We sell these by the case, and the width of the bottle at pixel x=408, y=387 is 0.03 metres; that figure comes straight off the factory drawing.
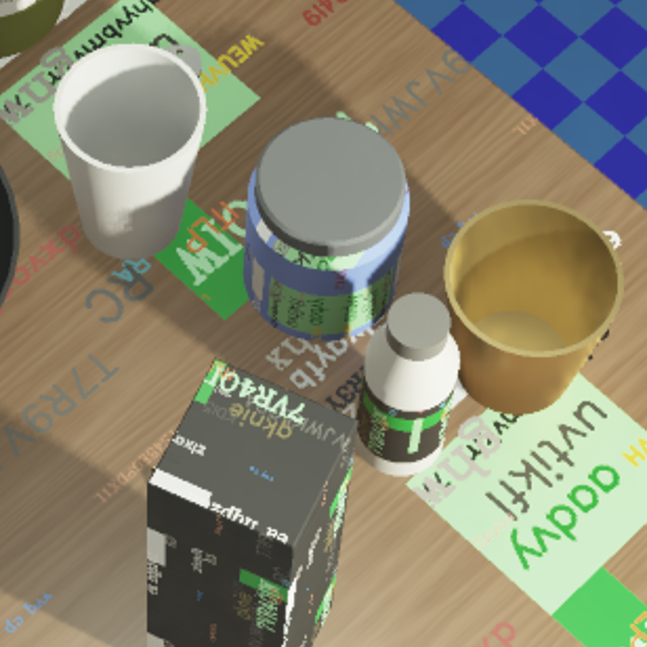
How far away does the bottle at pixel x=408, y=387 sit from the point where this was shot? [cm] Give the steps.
True size = 3.0 cm (as stated)
Edges: (363, 376), (452, 392)
Size in pixels = sqrt((452 - 363)**2 + (392 - 376)**2) = 90 px
Focal length ~ 2900 px
Depth = focal length * true size / size in pixels = 2900 * 3.0 / 90 = 96.7 cm
